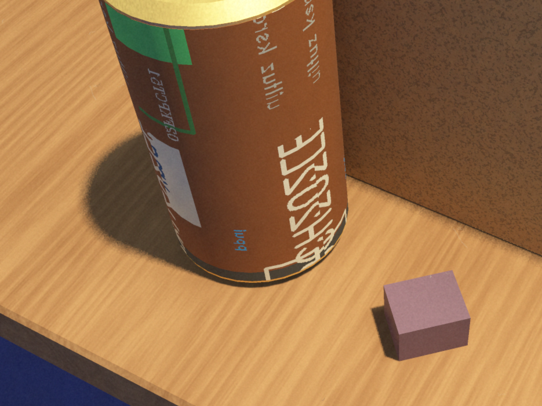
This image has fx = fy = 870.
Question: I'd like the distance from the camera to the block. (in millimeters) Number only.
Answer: 286

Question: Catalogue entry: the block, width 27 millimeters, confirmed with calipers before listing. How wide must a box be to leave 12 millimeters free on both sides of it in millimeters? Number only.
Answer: 51

